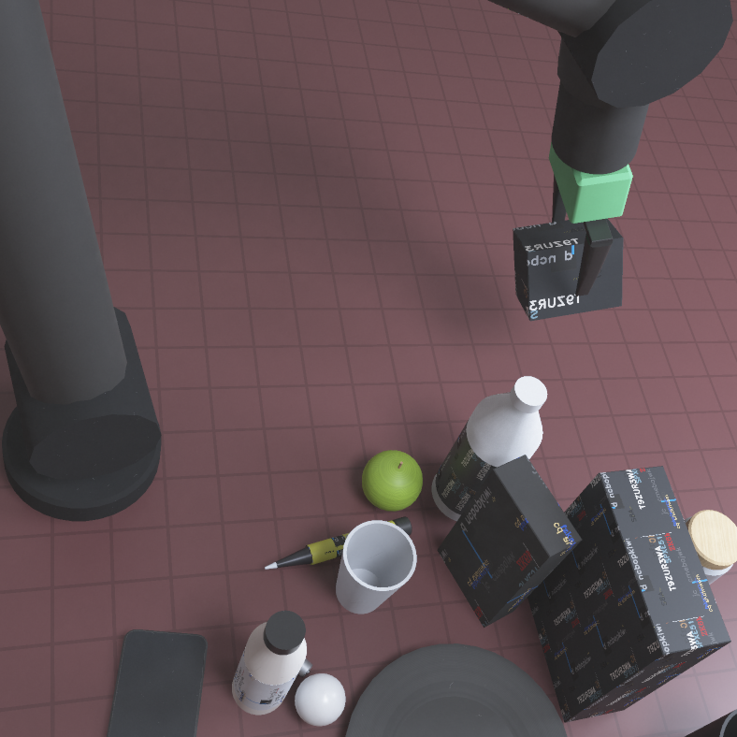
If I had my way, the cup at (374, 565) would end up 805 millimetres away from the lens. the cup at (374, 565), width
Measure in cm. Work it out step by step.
Depth ≈ 89.7 cm
Edge pixels: (336, 593), (405, 533)
Size in pixels = √((405 − 336)² + (593 − 533)²) = 91 px
Focal length ≈ 1010 px
Physical size = depth × size in pixels / focal length = 89.7 × 91 / 1010 = 8.1 cm
